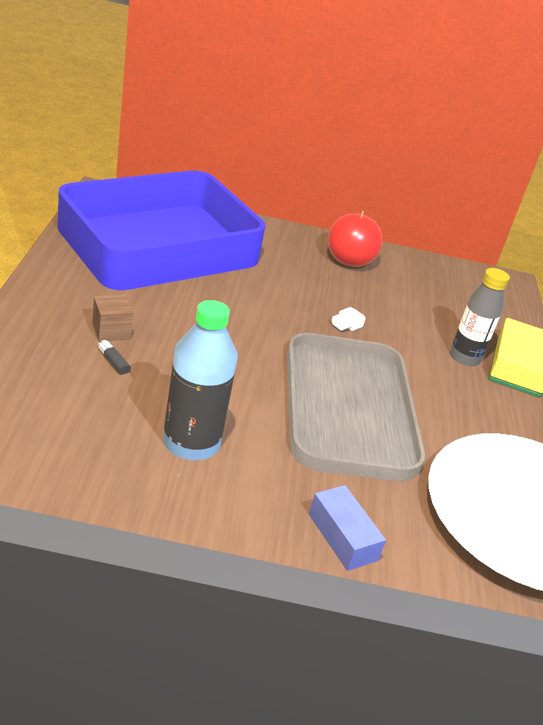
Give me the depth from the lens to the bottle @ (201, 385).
Around 31.1 in

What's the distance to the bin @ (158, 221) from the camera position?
Around 48.2 in

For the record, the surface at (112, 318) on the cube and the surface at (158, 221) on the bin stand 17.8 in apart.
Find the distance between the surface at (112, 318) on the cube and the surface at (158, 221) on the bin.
17.8 in

